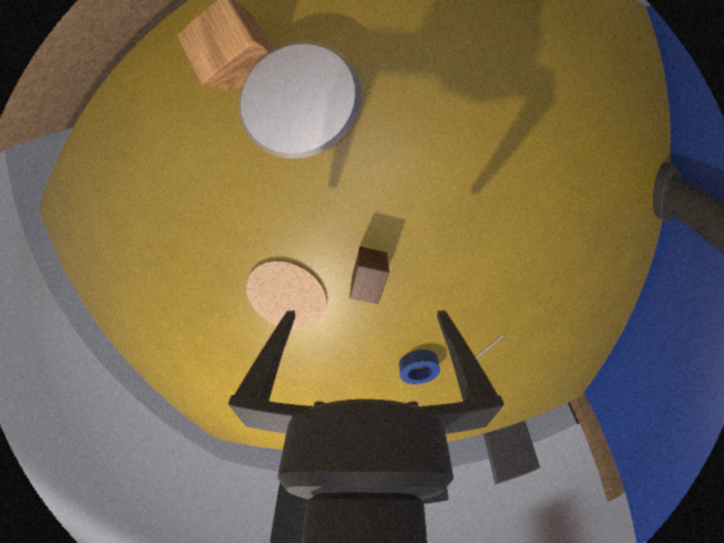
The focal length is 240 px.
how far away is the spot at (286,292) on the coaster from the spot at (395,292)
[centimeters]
Just about 11 cm.

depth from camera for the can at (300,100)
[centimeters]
Maybe 12.4 cm.

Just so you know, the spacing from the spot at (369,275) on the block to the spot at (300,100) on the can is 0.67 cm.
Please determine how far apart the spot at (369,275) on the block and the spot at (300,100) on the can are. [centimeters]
I think there's been a mix-up: it looks like 13.7 cm, not 0.67 cm.

